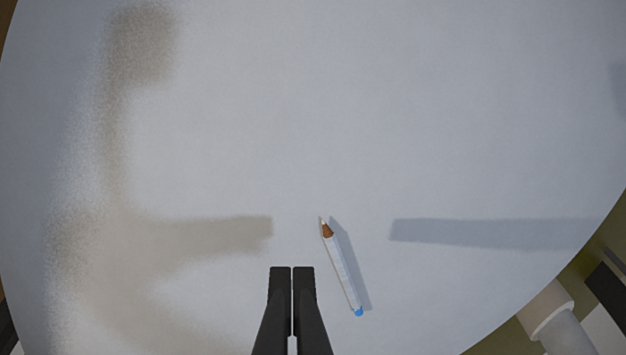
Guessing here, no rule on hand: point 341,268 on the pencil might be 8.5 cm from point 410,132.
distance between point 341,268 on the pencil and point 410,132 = 10.4 cm
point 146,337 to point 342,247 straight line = 25.7 cm
